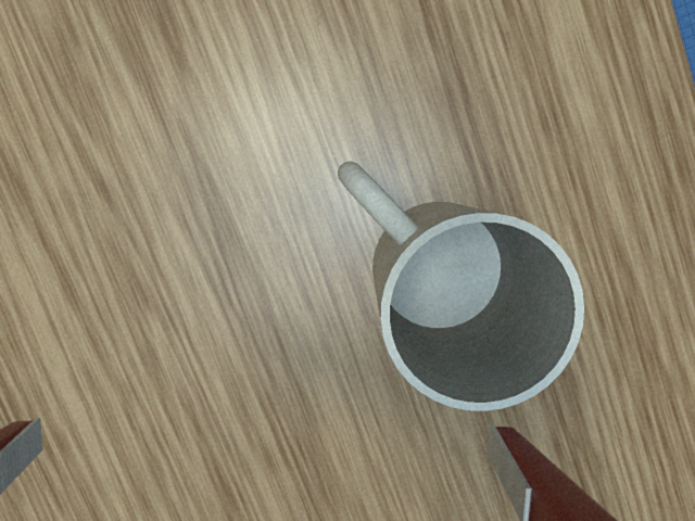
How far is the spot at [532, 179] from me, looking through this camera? Around 11.6in.
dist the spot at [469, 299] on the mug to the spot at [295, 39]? 6.2in or so.
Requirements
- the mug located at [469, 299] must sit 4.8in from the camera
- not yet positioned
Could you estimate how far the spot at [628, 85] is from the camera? 11.3in or so.
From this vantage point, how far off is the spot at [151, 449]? Close to 12.5in.
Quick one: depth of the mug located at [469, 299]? Around 11.8in.
